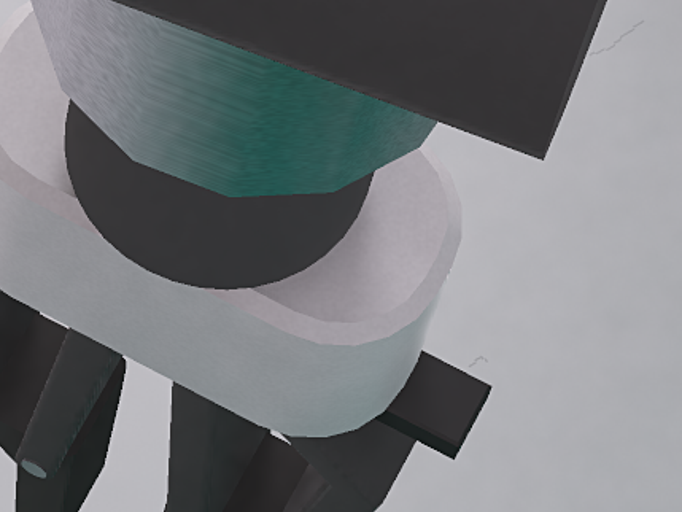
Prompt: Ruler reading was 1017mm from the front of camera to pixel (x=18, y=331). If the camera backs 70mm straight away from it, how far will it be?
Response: 1087mm

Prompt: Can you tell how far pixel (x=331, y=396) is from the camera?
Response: about 914mm

